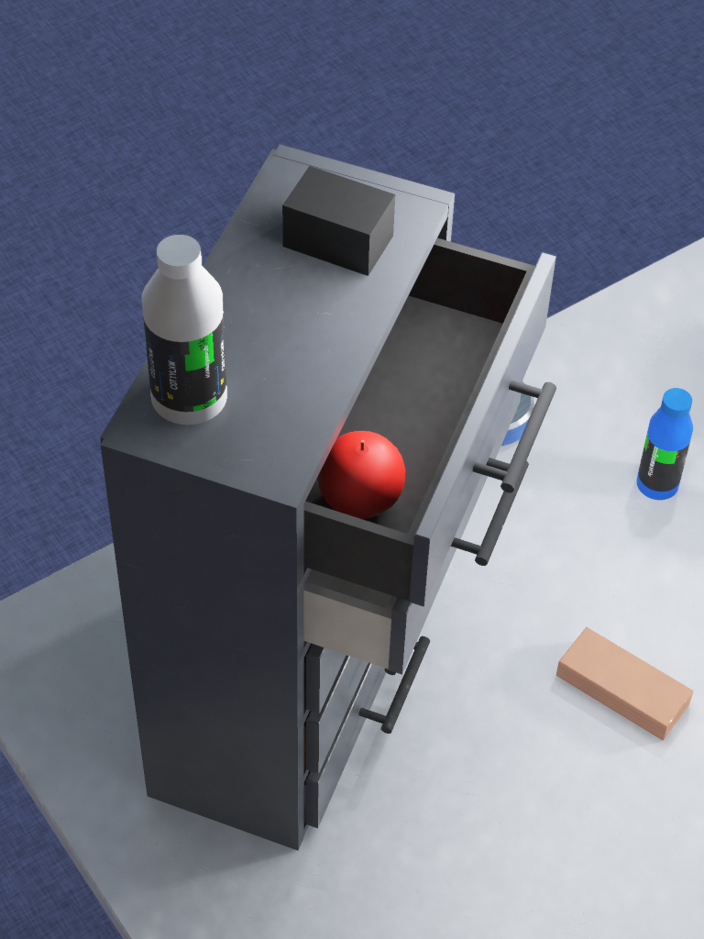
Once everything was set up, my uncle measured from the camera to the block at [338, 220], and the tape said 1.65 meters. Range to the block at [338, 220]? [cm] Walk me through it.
Distance ≈ 165.0 cm (from the question)
No estimate is needed, so the answer is 165.0 cm.
